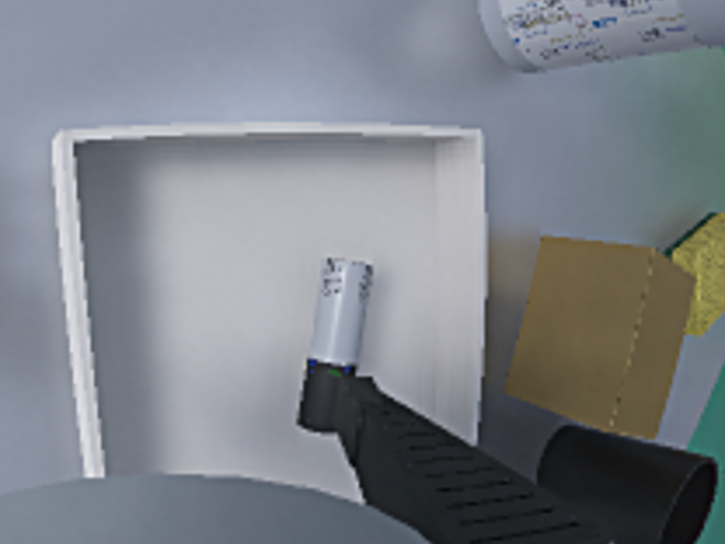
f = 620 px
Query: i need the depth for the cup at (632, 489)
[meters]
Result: around 0.304 metres
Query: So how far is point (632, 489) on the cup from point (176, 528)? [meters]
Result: around 0.321 metres
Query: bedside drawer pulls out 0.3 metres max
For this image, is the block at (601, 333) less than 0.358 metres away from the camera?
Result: yes
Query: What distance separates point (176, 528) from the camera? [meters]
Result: around 0.045 metres
